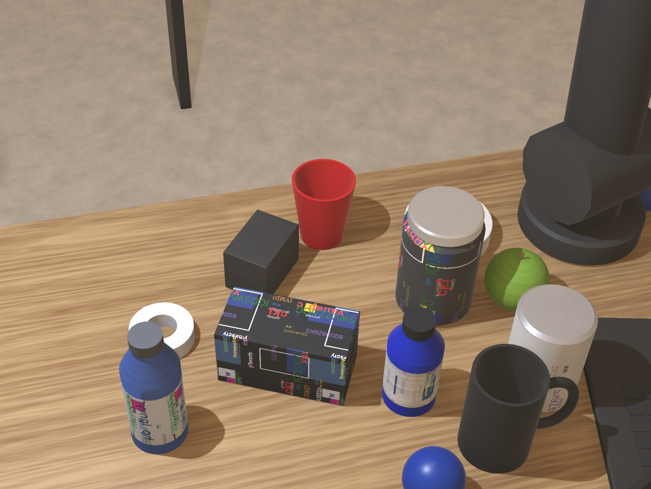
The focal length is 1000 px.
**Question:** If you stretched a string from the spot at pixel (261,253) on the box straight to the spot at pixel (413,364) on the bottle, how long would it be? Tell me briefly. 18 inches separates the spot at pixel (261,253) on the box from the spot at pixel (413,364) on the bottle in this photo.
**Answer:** I get 18 inches.

